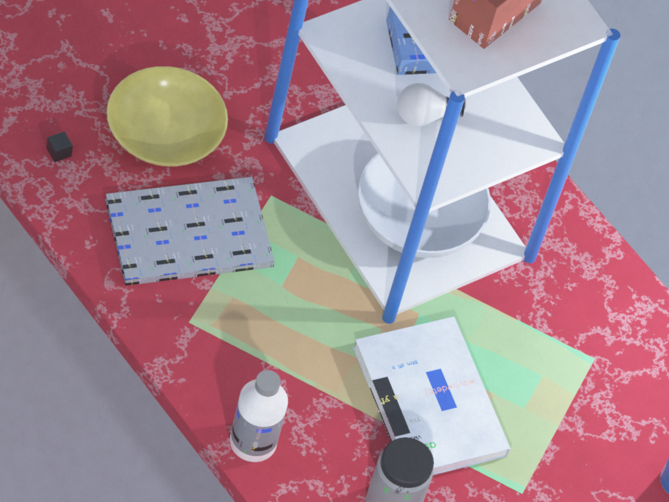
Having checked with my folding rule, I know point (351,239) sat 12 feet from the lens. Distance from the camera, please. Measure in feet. The stated value is 12 feet.
